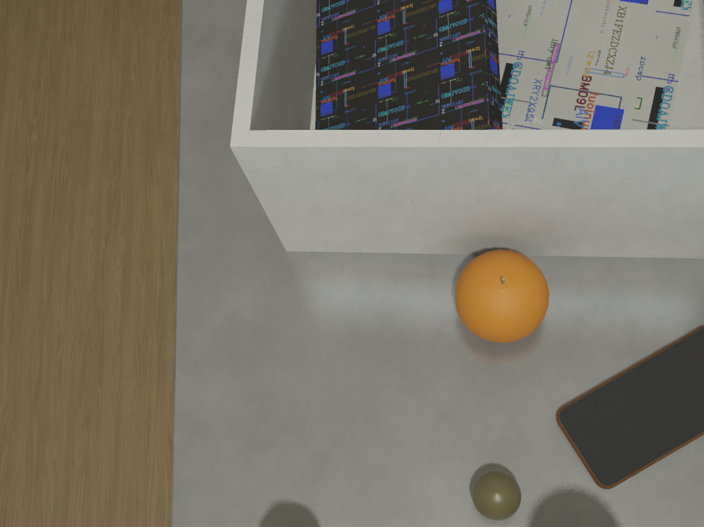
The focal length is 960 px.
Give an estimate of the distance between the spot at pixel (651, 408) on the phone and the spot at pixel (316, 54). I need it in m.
The distance from the spot at pixel (651, 408) on the phone to the spot at pixel (316, 54) is 0.412 m.
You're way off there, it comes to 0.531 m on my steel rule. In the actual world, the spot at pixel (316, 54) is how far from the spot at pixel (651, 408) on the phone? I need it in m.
Measured in 3D, the distance from the spot at pixel (651, 408) on the phone to the spot at pixel (316, 54) is 0.531 m.
